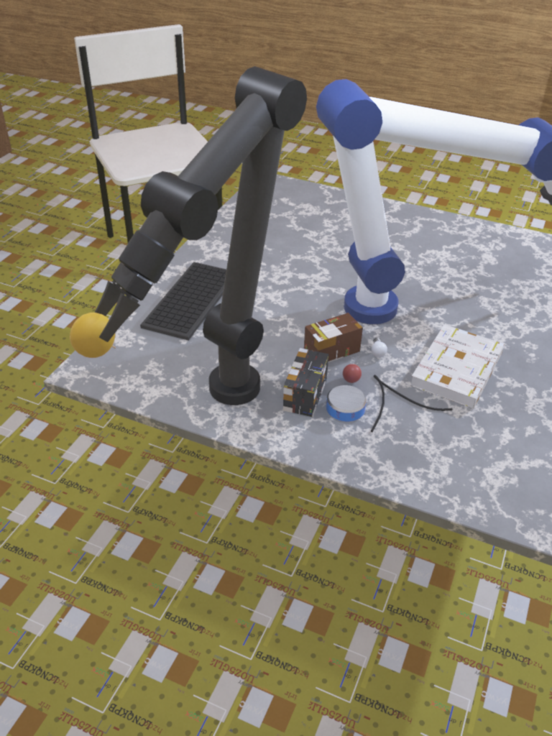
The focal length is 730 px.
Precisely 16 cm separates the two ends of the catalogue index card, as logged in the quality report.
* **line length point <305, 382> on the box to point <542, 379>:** 56 cm
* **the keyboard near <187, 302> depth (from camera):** 185 cm
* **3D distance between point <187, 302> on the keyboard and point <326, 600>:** 86 cm
